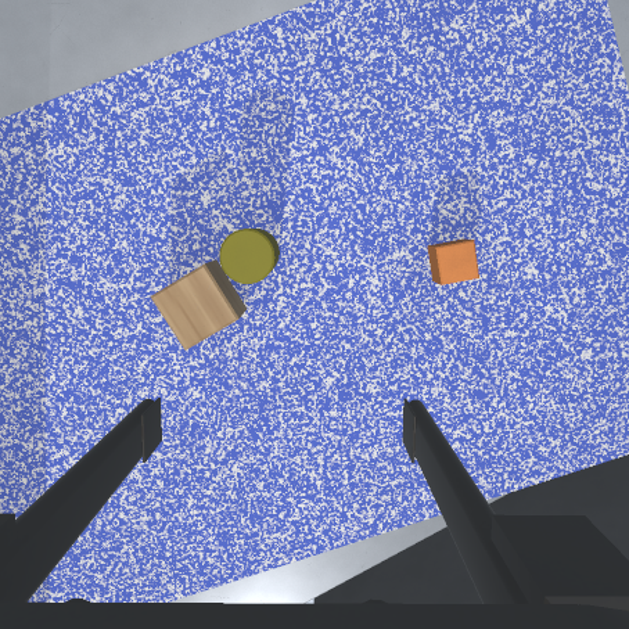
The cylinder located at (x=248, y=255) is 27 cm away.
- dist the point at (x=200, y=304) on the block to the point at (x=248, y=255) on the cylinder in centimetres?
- roughly 4.2 cm
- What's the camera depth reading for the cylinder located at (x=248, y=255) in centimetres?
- 27 cm
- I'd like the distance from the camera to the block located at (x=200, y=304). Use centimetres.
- roughly 28.2 cm
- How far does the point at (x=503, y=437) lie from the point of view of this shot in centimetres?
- roughly 34 cm
